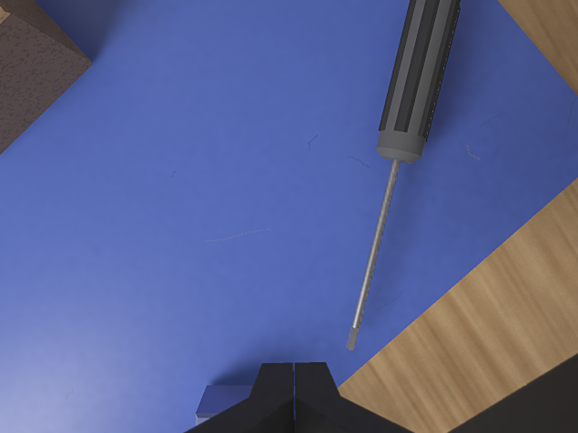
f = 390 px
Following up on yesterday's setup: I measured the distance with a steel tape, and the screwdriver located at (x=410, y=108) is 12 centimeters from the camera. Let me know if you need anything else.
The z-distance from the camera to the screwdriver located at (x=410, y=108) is 12 centimeters.
